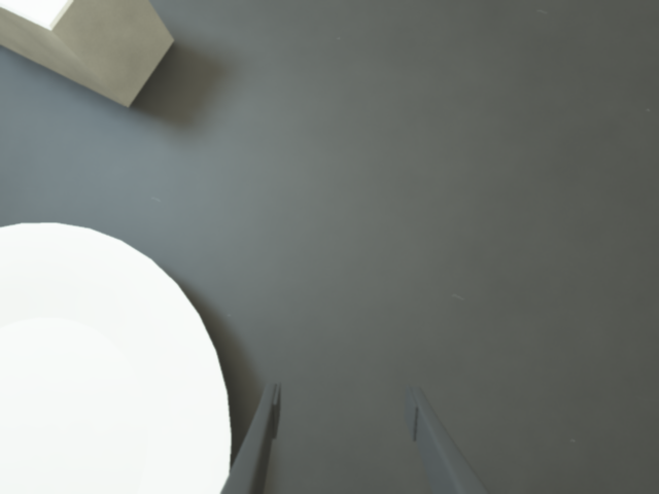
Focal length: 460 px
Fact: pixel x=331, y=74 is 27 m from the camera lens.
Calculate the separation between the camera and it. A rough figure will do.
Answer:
27 m can't be right. It looks like about 27 cm.
